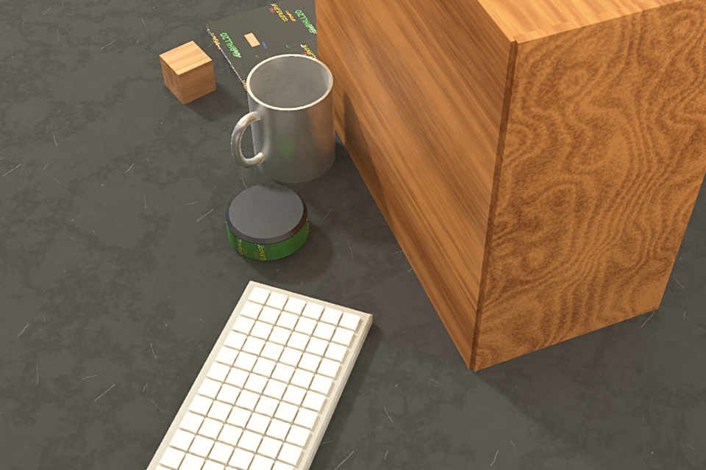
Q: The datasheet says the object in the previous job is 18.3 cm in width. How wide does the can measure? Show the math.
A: Distance ~ 104.7 cm
Opposite edges: (226, 227), (307, 217)
Size in the image = sqrt((307 - 226)**2 + (227 - 217)**2) = 82 px
Focal length ~ 1020 px
Actual size = distance * size in the image / focal length = 104.7 * 82 / 1020 = 8.4 cm
